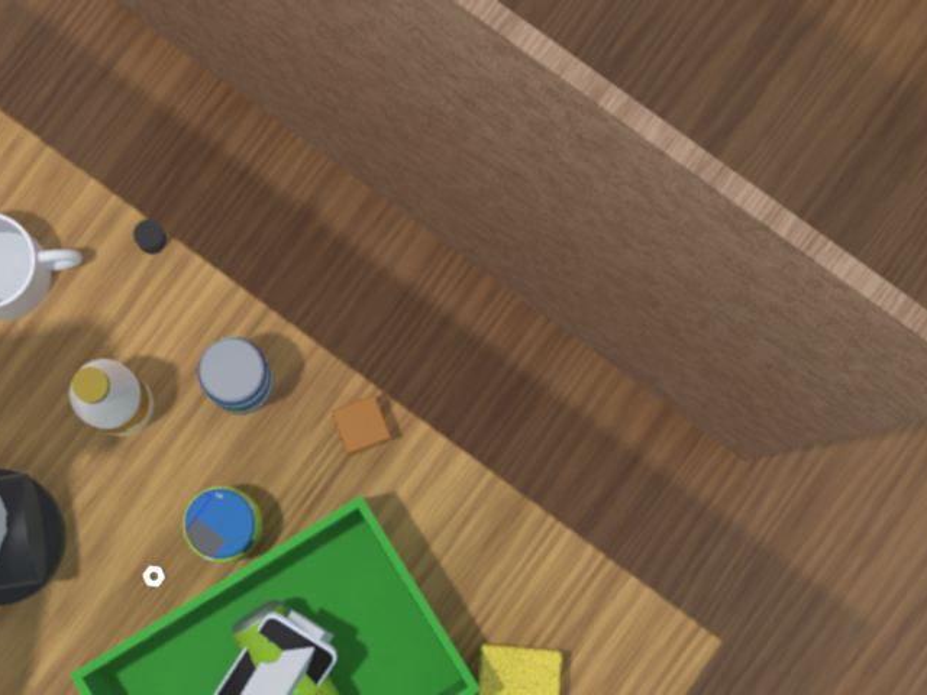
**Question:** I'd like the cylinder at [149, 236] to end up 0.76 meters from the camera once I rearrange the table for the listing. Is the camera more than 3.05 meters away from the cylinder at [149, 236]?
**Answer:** no

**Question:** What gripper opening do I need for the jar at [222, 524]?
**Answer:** 0.07 meters

